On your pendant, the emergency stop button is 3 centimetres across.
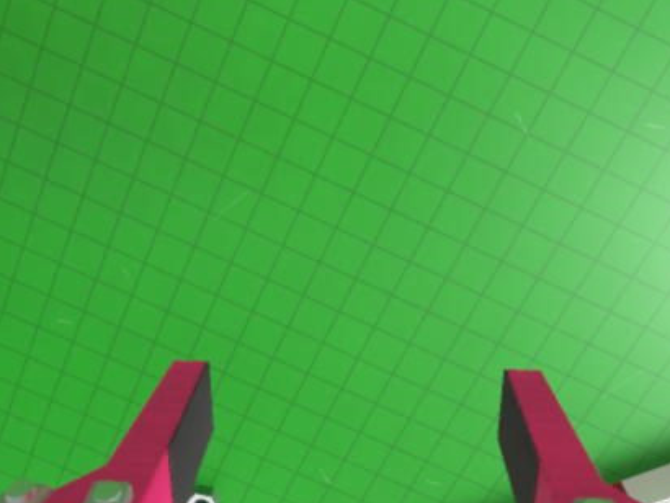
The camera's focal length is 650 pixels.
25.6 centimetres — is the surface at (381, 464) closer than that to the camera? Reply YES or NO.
NO.

